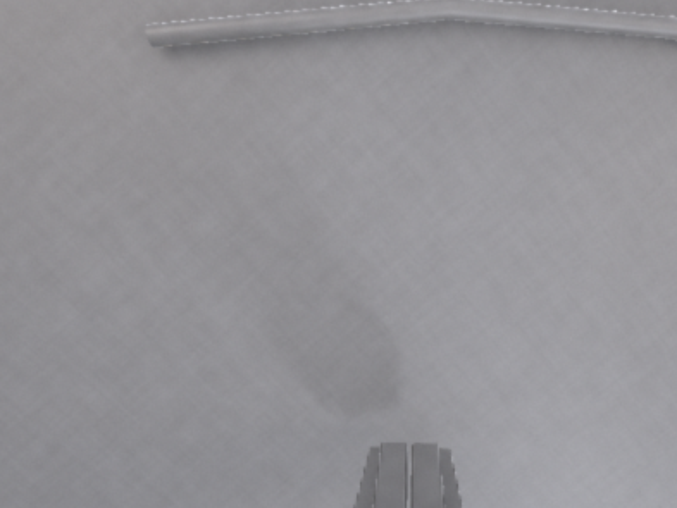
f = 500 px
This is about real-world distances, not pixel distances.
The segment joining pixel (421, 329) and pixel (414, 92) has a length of 6 cm.
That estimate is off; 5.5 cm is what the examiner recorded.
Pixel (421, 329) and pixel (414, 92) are 5.5 cm apart.
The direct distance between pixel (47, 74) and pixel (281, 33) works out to 4.9 cm.
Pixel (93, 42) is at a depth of 11.1 cm.
